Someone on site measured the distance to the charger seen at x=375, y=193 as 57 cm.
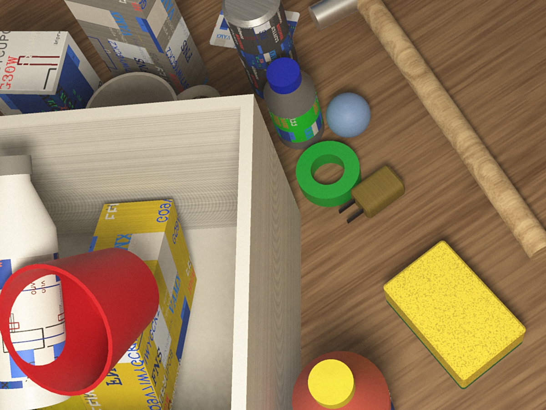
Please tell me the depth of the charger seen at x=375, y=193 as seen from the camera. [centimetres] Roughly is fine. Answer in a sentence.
Measured from the camera, the charger seen at x=375, y=193 is 57 cm away.
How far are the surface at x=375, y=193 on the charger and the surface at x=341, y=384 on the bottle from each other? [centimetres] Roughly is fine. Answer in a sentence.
The surface at x=375, y=193 on the charger and the surface at x=341, y=384 on the bottle are 19 cm apart.
